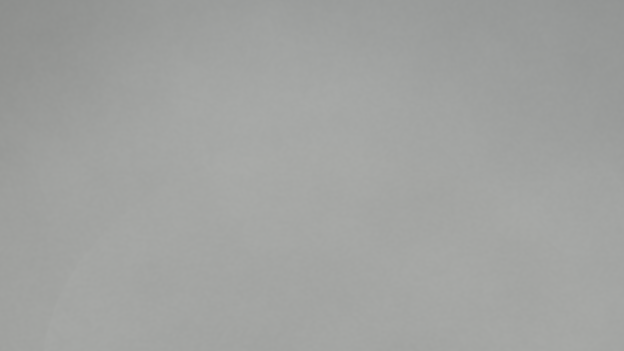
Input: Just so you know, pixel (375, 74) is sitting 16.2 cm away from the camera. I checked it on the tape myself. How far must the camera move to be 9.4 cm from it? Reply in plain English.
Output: That comes to 6.8 cm.
